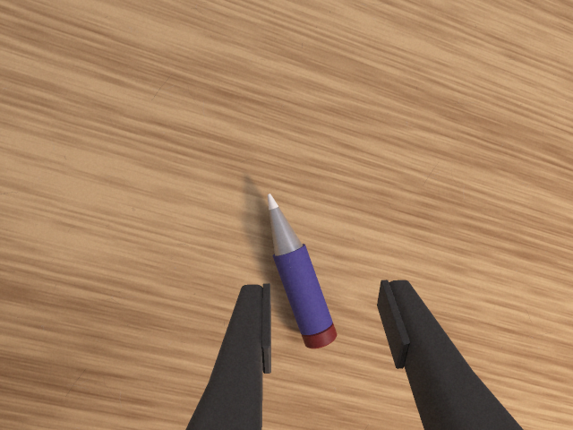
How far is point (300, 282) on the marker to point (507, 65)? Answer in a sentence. The Euclidean distance from point (300, 282) on the marker to point (507, 65) measures 184 millimeters.
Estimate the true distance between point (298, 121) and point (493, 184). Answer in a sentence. Point (298, 121) and point (493, 184) are 126 millimeters apart.
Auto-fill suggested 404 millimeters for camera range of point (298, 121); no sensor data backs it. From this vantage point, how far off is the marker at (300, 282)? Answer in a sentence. Measured from the camera, the marker at (300, 282) is 206 millimeters away.
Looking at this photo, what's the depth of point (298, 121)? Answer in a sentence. Relative to the camera, point (298, 121) sits at a depth of 223 millimeters.
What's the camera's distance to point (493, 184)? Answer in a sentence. The range from the camera to point (493, 184) is 244 millimeters.
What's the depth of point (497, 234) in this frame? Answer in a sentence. Along the camera's viewing axis, point (497, 234) is 245 millimeters out.
